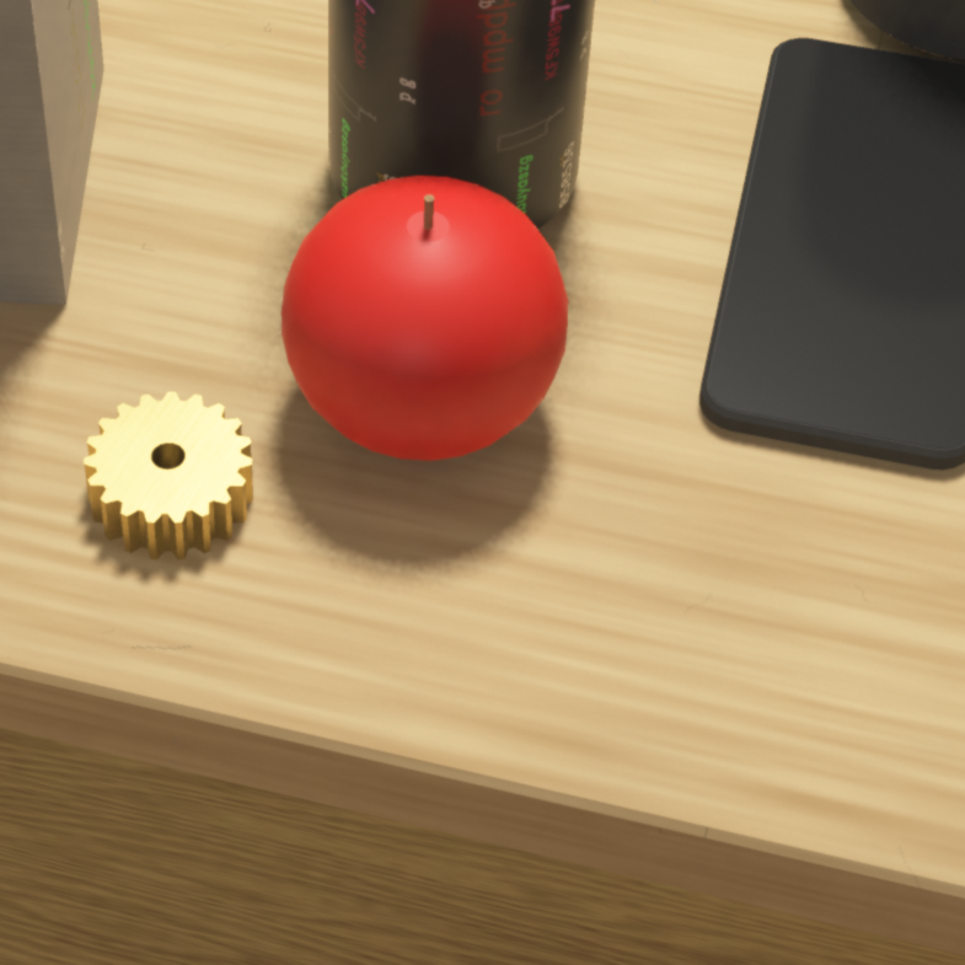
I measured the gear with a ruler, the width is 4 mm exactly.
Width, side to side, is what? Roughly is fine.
4 mm can't be right. It looks like about 4 cm.
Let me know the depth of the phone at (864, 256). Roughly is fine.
Approx. 76 cm.
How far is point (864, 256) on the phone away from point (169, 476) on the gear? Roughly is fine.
Approx. 21 cm.
